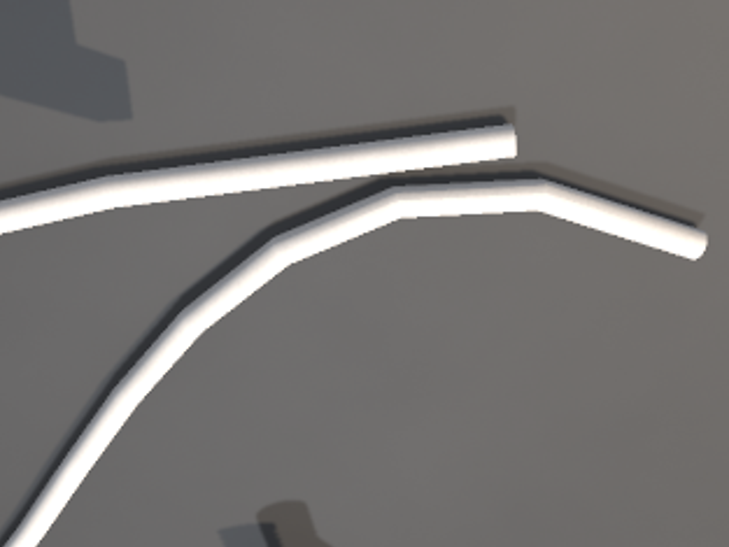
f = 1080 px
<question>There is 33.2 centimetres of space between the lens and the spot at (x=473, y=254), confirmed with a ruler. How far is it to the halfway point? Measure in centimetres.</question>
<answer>16.6 centimetres</answer>
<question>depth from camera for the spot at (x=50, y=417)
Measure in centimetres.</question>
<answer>35.6 centimetres</answer>
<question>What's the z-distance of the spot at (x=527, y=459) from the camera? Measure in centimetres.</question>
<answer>38.7 centimetres</answer>
